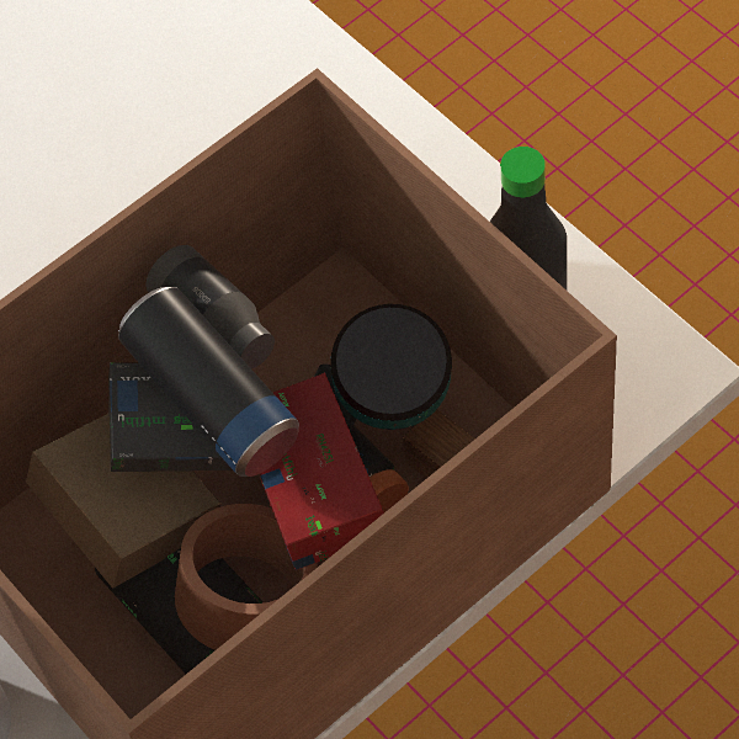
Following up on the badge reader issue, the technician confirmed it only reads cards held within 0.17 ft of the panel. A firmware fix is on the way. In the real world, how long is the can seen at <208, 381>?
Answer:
~0.5 ft
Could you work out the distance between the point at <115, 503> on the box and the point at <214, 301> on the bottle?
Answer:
~0.5 ft
